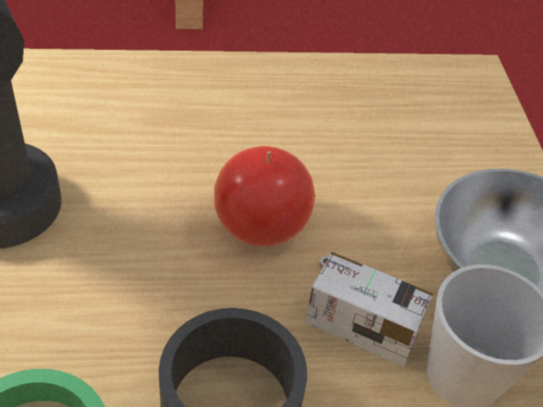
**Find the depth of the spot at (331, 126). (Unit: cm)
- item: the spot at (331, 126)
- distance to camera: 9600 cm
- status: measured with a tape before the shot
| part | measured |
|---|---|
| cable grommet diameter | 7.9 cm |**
About 70.1 cm, going by the photo. Is 9600 cm a typo?

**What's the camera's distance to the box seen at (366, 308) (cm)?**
~50.9 cm.

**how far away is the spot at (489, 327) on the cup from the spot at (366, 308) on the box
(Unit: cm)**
~9.2 cm.

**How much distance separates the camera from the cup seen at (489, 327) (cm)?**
~52.8 cm.

